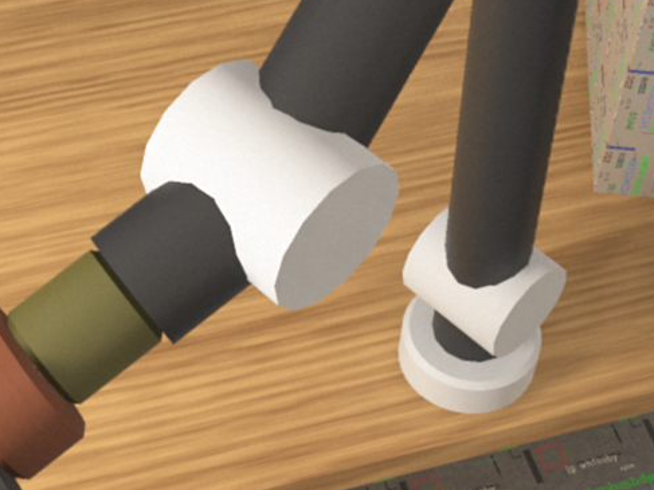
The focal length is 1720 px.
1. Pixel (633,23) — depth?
~116.2cm
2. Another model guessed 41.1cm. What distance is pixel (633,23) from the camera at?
~116.2cm
